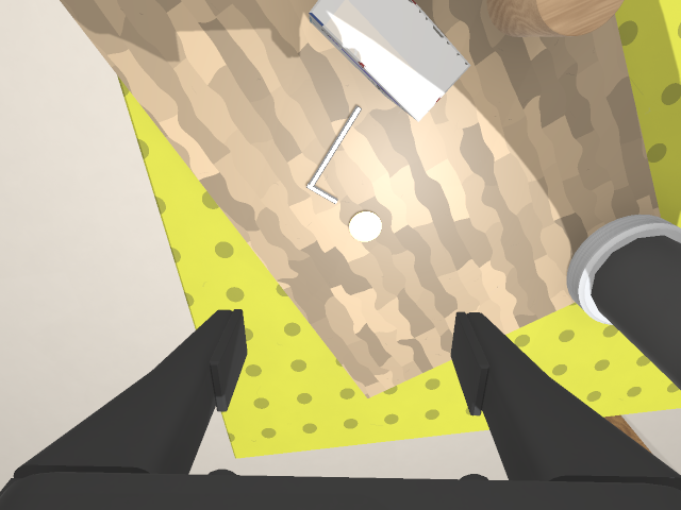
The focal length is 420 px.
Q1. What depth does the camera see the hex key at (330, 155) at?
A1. about 279 millimetres

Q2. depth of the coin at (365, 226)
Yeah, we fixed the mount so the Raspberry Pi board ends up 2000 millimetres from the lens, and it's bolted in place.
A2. about 305 millimetres

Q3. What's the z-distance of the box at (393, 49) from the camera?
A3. about 168 millimetres

